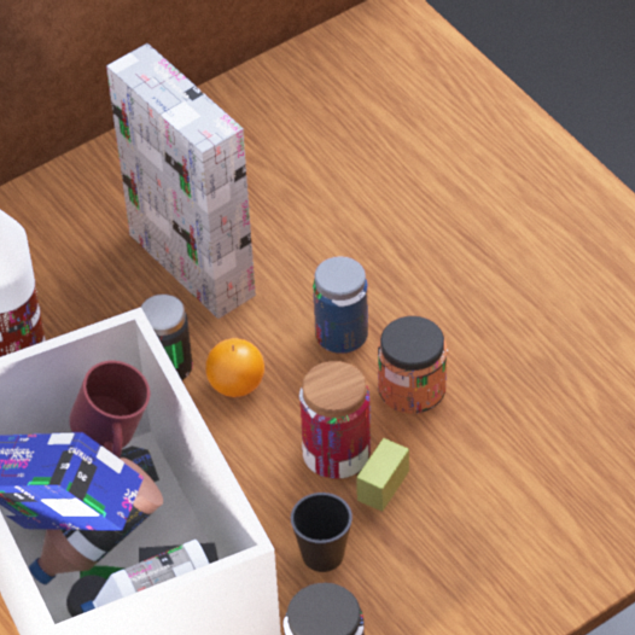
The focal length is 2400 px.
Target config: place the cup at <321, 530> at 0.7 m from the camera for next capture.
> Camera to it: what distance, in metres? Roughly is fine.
2.9 m
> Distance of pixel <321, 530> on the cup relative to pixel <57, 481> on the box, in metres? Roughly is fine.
0.4 m
